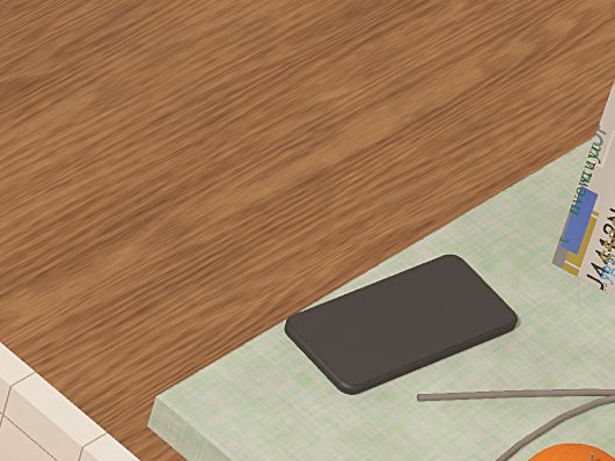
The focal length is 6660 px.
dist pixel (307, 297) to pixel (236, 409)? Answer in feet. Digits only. 4.7
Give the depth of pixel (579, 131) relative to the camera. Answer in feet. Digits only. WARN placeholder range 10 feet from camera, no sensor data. 18.7
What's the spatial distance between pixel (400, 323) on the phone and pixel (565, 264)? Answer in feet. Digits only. 0.4
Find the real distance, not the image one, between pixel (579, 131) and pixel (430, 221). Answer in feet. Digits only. 0.6
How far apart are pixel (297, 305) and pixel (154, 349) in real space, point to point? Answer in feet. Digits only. 0.5
